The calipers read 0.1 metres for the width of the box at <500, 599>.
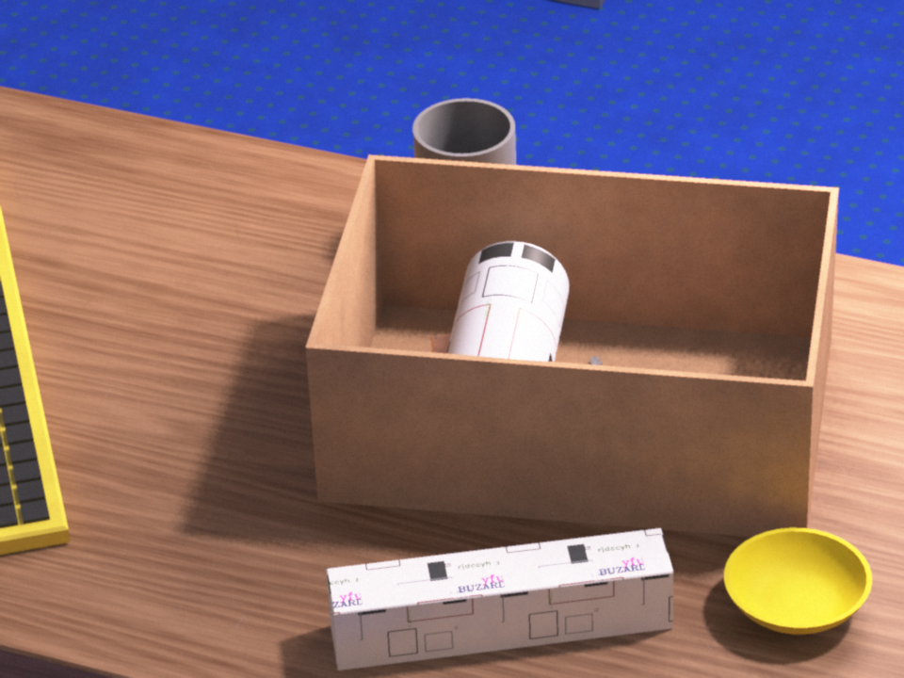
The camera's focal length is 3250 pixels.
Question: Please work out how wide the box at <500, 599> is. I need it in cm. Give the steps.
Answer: Physical size = 10.0 cm (your figure)
Answer: 10.0 cm
